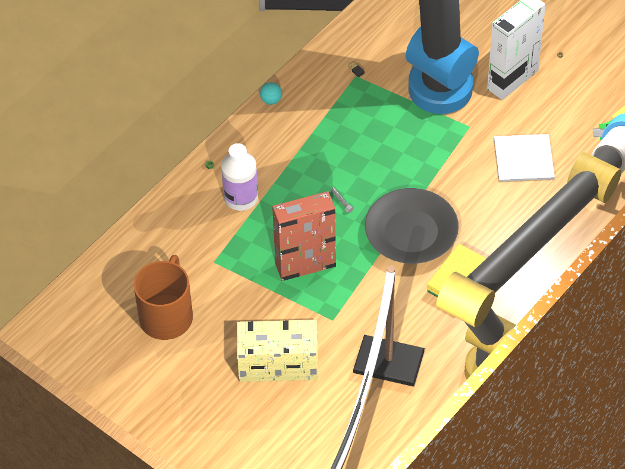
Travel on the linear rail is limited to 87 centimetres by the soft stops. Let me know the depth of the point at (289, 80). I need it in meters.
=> 3.77 meters.
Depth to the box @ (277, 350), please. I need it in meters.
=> 3.33 meters.
